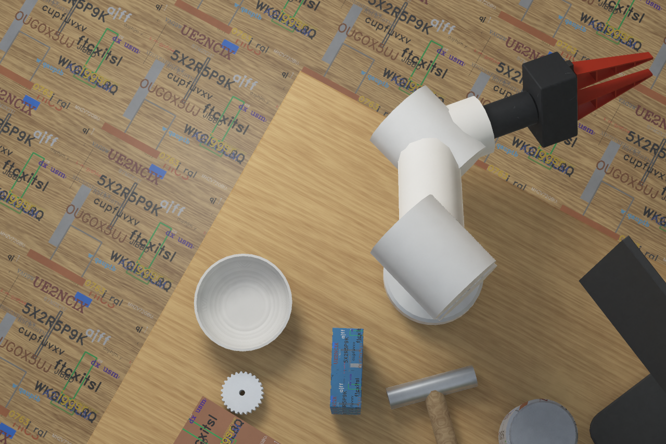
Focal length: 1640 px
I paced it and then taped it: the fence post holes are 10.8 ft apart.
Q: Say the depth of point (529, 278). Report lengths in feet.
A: 6.7
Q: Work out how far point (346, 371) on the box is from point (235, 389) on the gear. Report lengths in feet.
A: 0.7
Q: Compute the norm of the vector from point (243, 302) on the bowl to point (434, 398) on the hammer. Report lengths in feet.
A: 0.9
